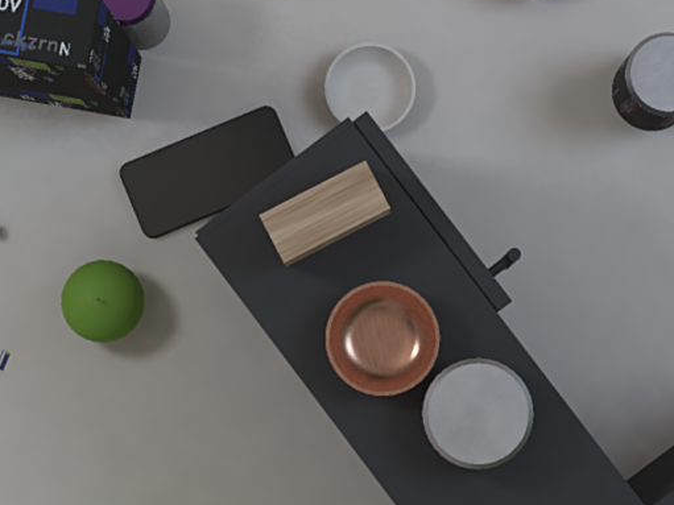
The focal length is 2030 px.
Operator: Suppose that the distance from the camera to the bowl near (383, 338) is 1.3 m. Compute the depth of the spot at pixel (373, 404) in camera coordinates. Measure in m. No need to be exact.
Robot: 1.3
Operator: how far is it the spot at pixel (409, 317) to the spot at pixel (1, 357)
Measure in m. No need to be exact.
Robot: 0.4
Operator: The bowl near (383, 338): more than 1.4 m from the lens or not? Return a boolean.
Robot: false
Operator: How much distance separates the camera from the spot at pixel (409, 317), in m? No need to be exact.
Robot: 1.3
